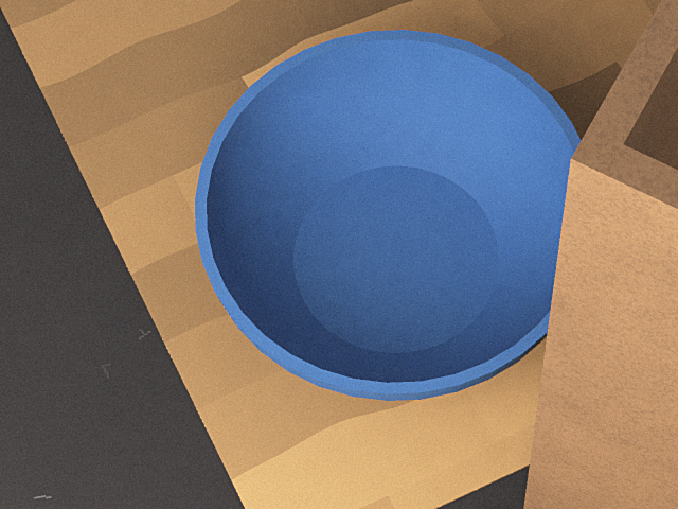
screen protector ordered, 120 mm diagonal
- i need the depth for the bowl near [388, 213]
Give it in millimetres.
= 682
